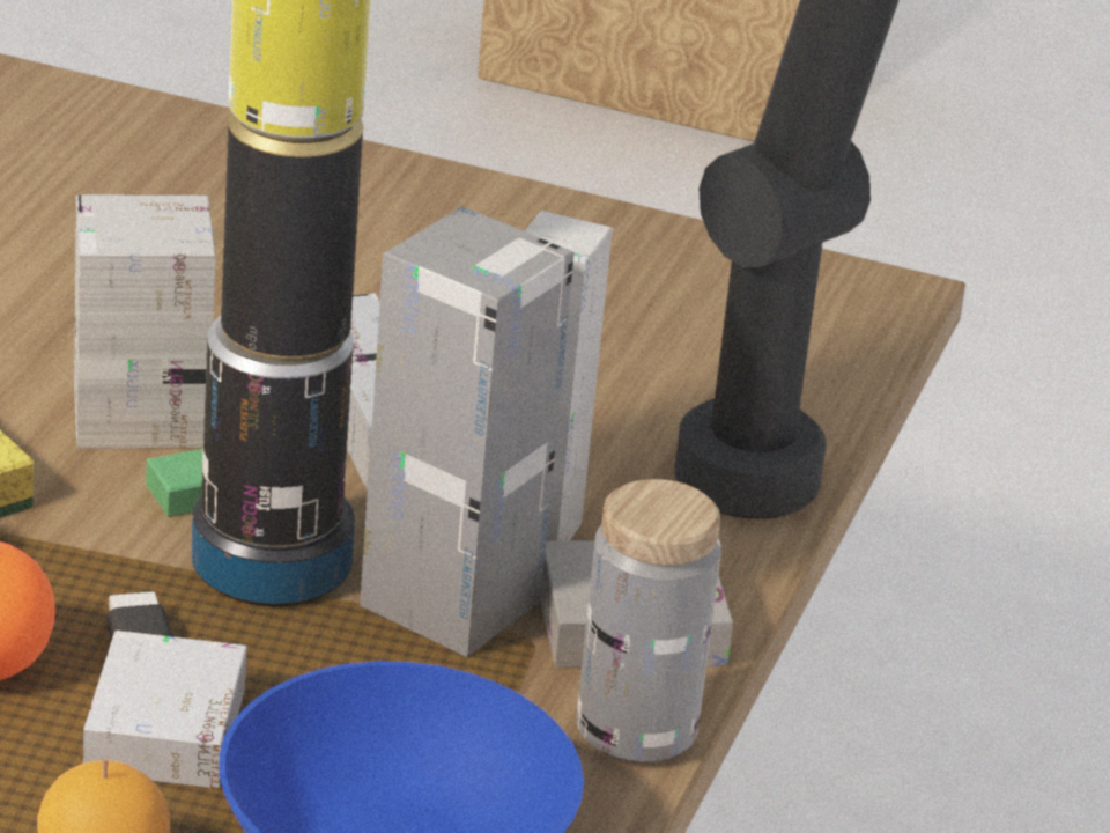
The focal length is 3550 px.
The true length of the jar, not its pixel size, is 14 cm.
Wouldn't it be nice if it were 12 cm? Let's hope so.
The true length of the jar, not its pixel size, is 14 cm.
